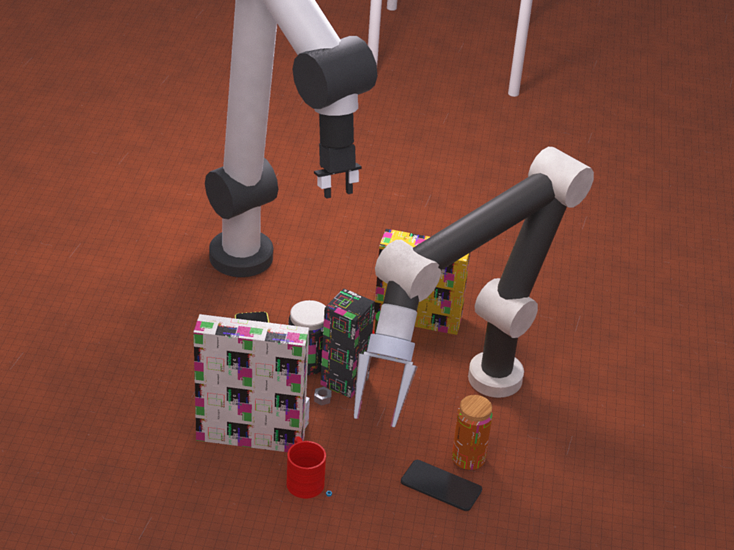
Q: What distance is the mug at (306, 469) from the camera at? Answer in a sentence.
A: The camera is 2.57 m from the mug at (306, 469).
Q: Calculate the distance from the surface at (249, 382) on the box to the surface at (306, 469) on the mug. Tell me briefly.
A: About 0.19 m, straight-line.
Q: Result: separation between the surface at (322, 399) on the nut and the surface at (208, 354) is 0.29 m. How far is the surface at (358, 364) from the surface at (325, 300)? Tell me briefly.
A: 0.42 m
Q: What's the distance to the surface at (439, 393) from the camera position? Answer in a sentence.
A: The depth is 2.61 m.
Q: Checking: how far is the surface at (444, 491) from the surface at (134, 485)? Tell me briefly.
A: 0.52 m
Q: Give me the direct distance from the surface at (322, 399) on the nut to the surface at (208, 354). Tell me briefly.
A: 0.29 m
